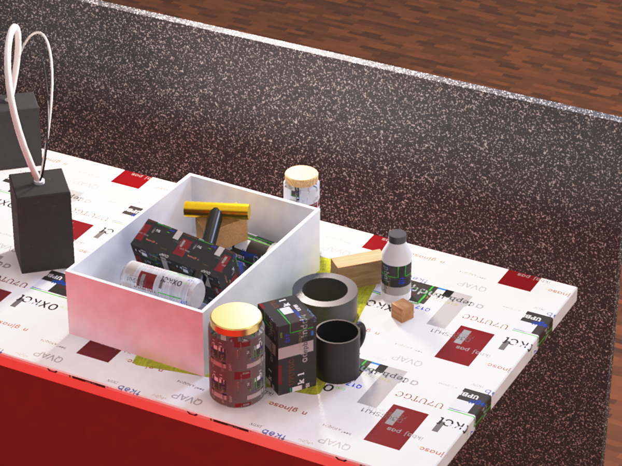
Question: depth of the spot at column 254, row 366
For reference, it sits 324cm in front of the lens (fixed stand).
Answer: 324cm

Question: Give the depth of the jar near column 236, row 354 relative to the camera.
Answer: 322cm

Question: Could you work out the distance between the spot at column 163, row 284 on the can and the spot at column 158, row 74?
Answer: 77cm

